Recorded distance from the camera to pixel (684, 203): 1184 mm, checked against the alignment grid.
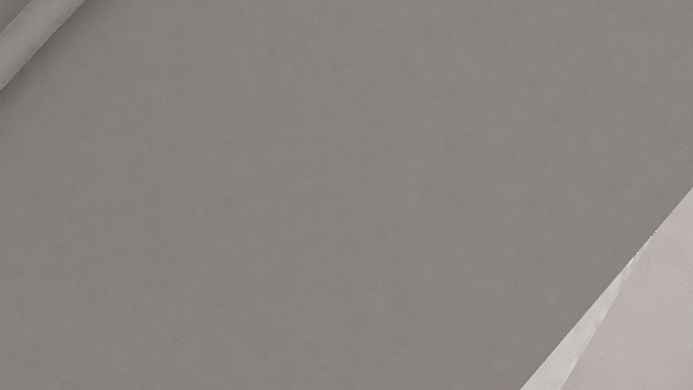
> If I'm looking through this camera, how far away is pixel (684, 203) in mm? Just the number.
1184
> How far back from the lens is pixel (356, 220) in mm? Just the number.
295
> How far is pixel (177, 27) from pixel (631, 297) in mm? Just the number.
905
